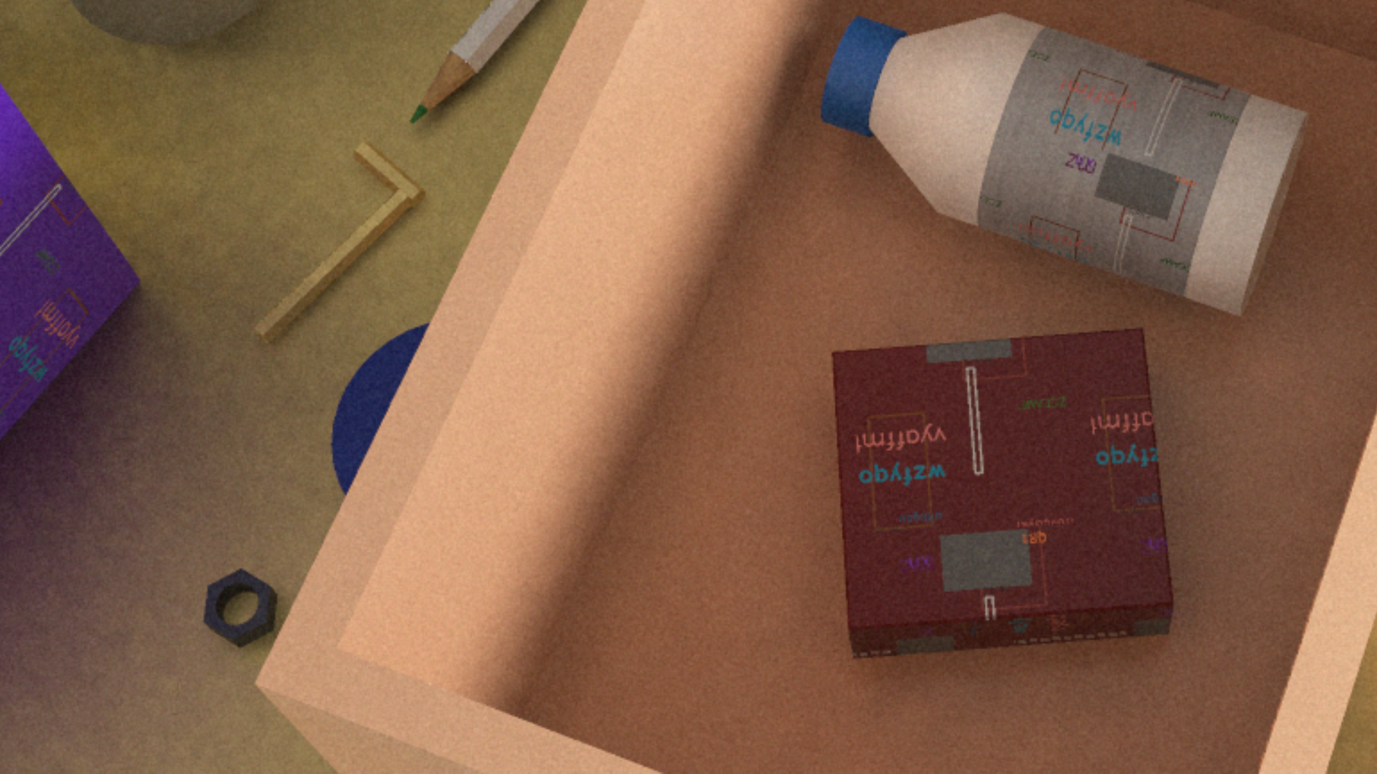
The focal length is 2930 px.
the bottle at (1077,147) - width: 0.055 m
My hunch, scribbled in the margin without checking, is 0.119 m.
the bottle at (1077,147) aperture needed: 0.055 m
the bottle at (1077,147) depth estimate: 0.742 m
